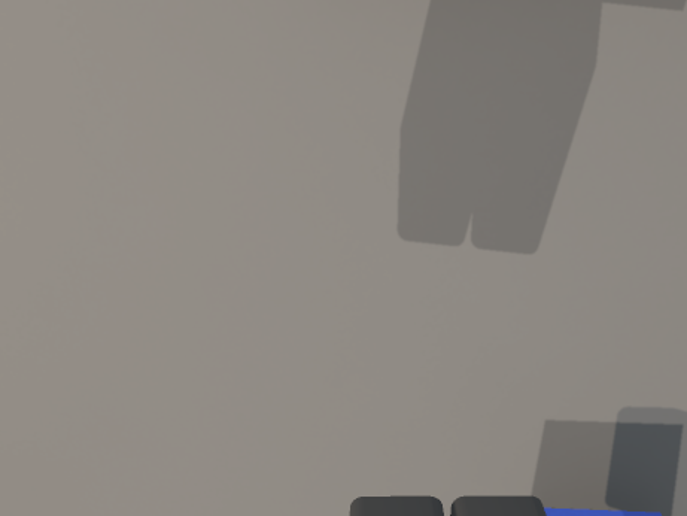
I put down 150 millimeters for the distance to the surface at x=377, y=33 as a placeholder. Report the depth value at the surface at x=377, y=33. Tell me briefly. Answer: Looks like 113 millimeters.
